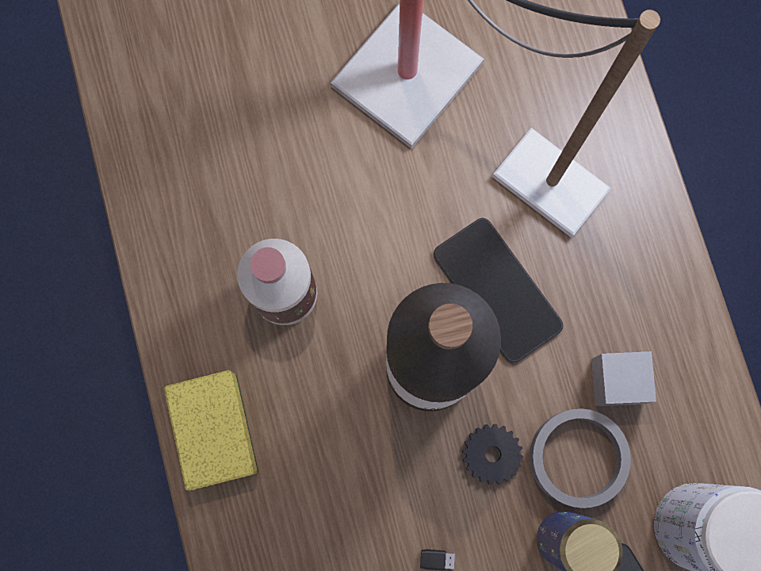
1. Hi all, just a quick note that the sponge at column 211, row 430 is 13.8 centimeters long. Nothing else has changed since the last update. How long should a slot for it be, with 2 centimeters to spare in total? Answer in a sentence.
That comes to 15.8 centimeters.
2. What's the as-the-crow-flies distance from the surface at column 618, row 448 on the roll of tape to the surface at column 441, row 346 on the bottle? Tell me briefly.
46.9 centimeters
